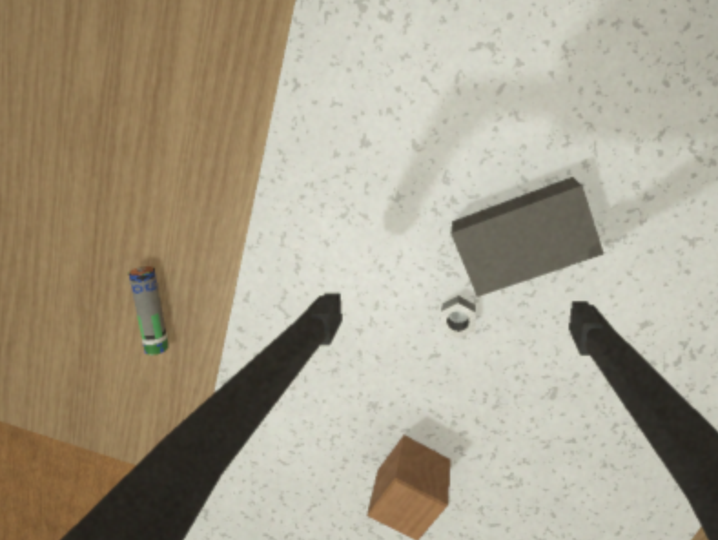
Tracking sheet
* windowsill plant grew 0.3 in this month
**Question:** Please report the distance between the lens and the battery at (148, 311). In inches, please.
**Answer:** 9.4 in

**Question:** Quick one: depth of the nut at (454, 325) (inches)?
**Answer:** 8.2 in

